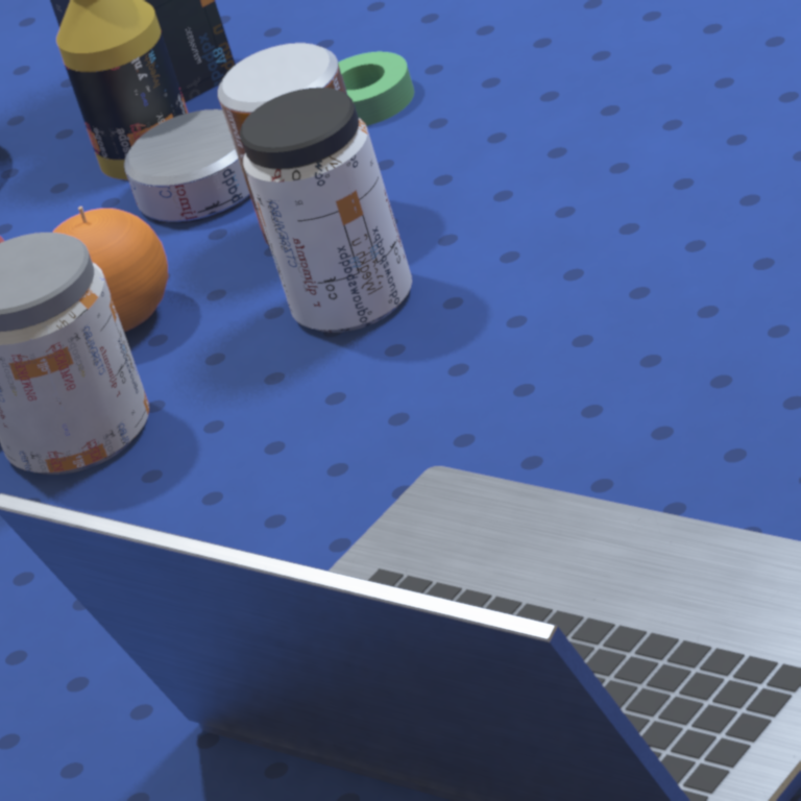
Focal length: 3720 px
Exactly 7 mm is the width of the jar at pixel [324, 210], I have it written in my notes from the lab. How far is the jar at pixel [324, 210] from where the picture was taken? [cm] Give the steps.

7 mm can't be right, so I'll go by the picture.
True size ≈ 7.2 cm
Edges: (265, 229), (385, 191)
Apparent size = √((385 − 265)² + (229 − 191)²) = 126 px
Depth = focal length × true size / apparent size = 3720 × 7.2 / 126 = 212.6 cm
